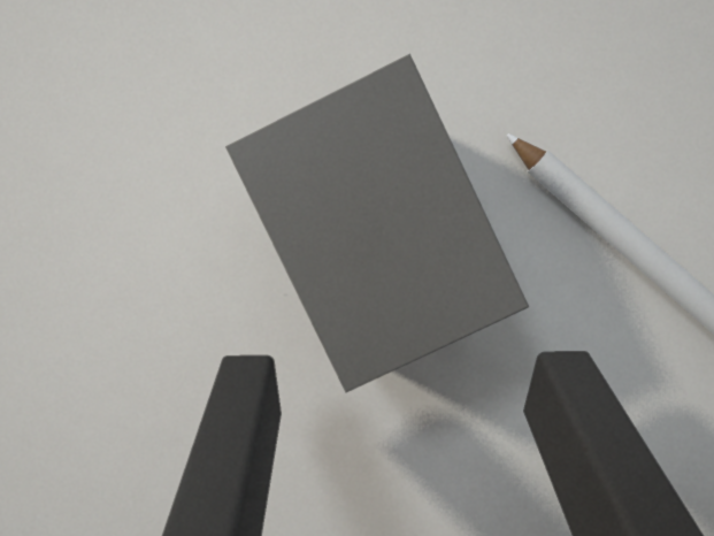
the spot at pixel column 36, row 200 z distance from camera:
13.2 centimetres
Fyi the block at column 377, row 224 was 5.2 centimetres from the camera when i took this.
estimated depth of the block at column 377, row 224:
5.2 centimetres
